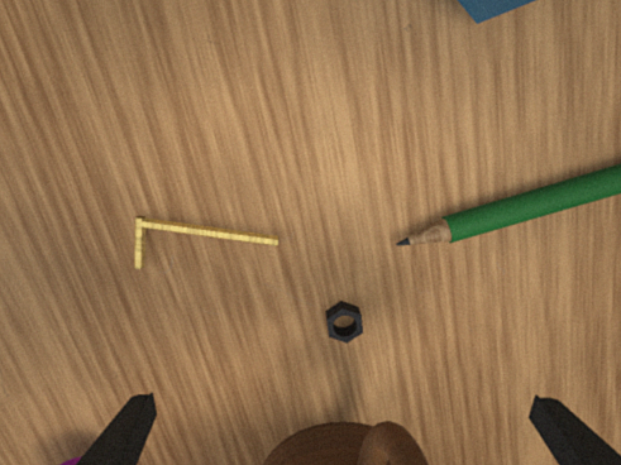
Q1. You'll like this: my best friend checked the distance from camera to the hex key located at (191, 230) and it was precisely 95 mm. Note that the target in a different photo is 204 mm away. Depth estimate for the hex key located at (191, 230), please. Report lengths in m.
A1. 0.095 meters

